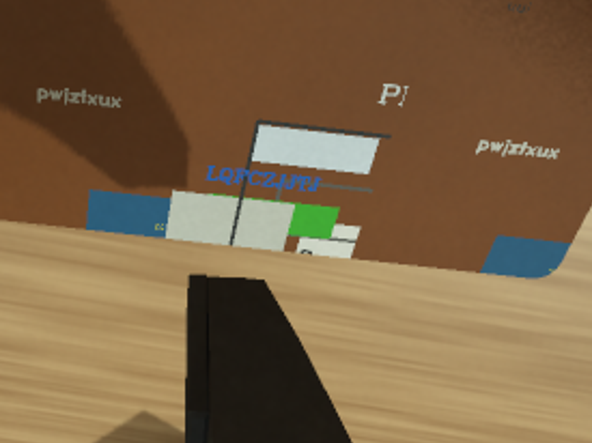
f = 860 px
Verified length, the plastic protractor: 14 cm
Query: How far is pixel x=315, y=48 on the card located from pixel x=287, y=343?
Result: About 3.6 cm
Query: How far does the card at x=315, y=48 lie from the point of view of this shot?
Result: About 10.6 cm
